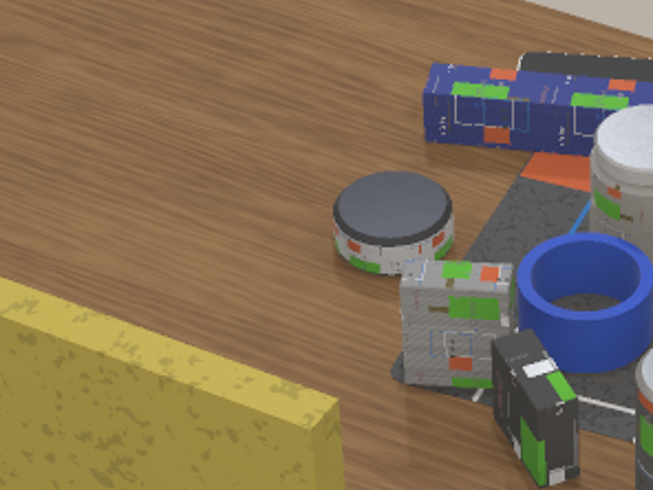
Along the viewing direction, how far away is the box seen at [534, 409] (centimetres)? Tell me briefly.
It's about 196 centimetres away.
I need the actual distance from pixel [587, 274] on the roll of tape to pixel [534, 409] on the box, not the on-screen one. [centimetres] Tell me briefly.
Approximately 20 centimetres.
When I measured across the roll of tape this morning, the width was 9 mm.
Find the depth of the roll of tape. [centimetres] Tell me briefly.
I'd say 215 centimetres.
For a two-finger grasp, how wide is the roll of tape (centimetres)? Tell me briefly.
9 mm can't be right. It looks like about 9 centimetres.
